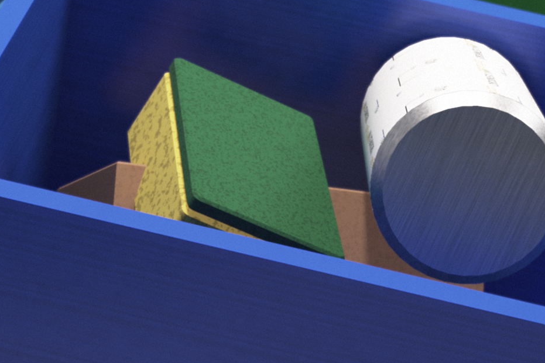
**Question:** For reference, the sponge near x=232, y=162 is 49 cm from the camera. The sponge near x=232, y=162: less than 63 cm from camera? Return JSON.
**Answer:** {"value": true}

